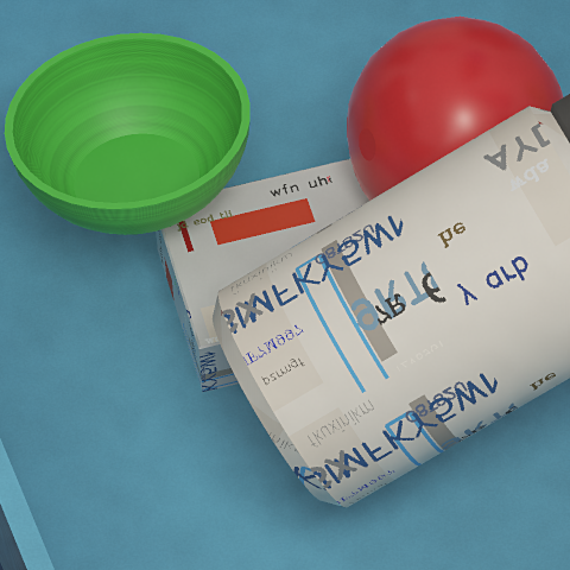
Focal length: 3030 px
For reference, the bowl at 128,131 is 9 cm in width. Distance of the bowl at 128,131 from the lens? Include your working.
Real span = 9.0 cm (given)
Edges: (5, 134), (248, 134)
Span in pixels = 248 - 5 = 243 px
Depth = focal length · real span / span in pixels = 3030 · 9.0 / 243 = 112.2 cm
